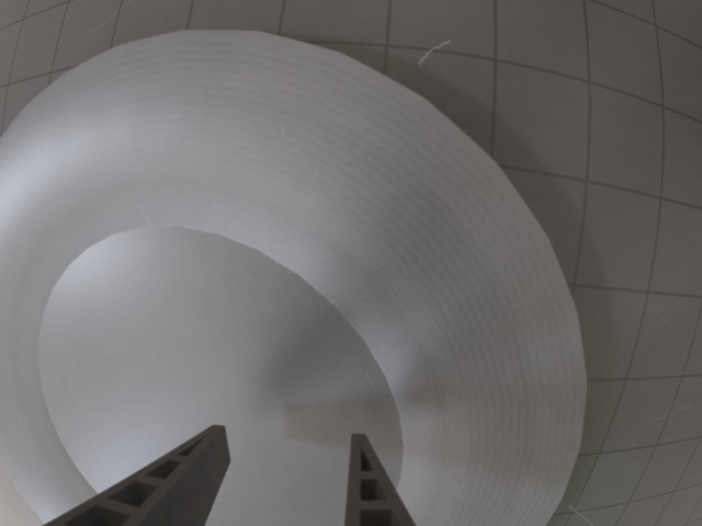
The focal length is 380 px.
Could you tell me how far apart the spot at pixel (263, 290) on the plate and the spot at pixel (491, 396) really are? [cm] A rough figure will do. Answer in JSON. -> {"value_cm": 7}
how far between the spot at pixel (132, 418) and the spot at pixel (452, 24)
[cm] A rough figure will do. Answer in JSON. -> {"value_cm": 16}
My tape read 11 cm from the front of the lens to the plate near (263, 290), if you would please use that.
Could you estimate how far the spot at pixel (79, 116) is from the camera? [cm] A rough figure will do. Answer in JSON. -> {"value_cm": 10}
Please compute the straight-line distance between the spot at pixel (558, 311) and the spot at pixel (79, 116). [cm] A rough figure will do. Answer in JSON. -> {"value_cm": 15}
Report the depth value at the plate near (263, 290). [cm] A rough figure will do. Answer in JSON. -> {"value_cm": 11}
